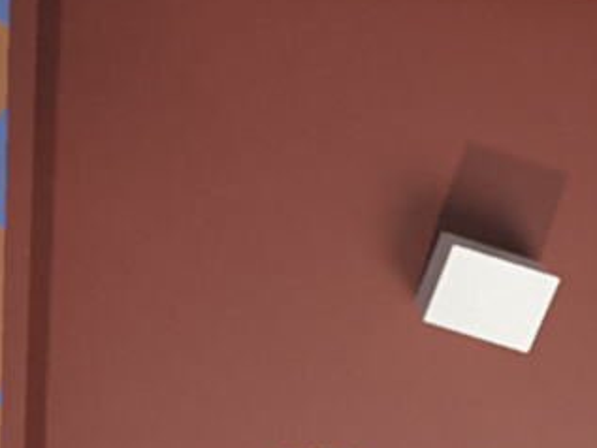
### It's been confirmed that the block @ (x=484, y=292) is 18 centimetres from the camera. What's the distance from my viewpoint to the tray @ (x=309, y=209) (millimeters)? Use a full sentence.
Seen from the camera, the tray @ (x=309, y=209) lies at a depth of 190 millimeters.

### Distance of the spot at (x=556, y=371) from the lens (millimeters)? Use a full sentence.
The camera is separated from the spot at (x=556, y=371) by 204 millimeters.

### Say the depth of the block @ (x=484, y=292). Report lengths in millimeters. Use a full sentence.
The distance between the lens and the block @ (x=484, y=292) is 180 millimeters.

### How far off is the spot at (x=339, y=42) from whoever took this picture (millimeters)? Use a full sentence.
The spot at (x=339, y=42) is at a depth of 176 millimeters.

